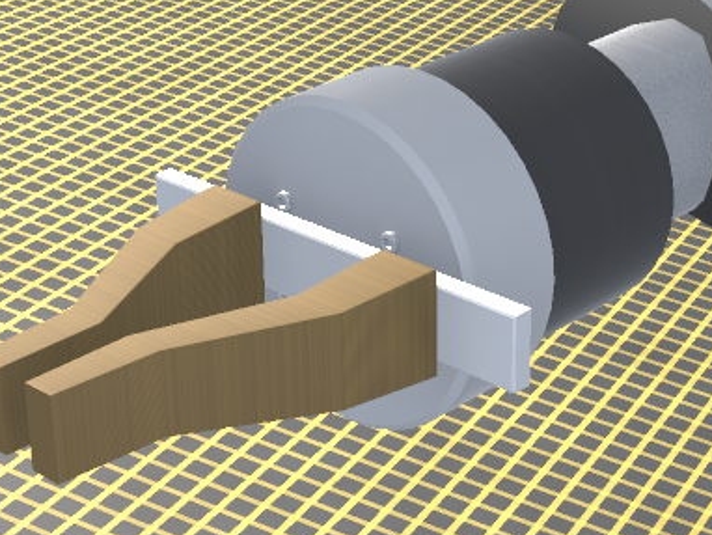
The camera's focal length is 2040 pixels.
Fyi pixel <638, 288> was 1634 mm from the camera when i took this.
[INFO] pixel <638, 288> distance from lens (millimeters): 1634
